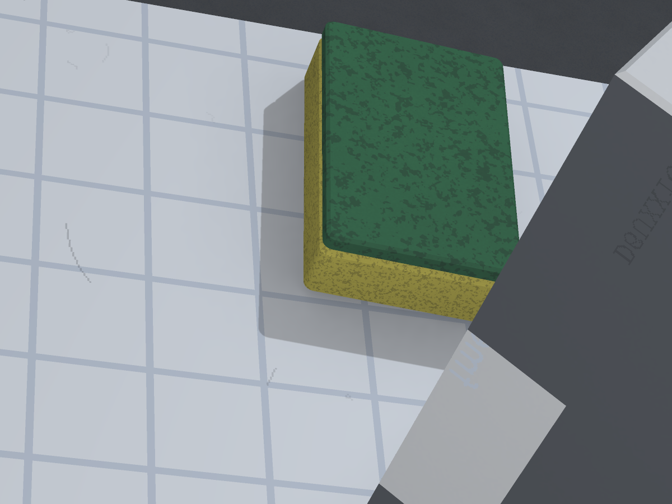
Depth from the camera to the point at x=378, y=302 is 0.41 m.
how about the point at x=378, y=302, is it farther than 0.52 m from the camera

no

